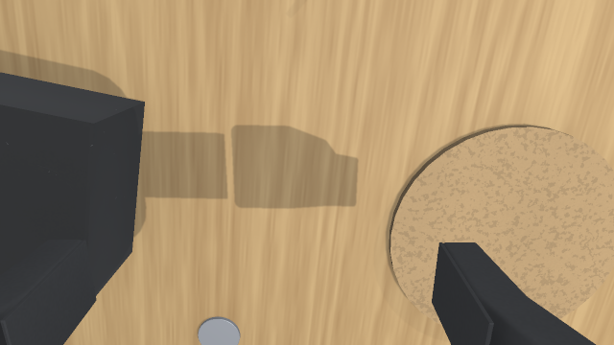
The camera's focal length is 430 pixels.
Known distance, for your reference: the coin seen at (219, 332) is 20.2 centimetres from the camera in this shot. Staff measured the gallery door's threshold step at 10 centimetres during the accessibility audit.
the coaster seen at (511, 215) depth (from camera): 17.8 centimetres
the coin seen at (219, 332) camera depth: 20.2 centimetres
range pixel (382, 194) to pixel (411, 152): 2.1 centimetres
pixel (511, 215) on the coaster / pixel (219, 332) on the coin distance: 14.2 centimetres
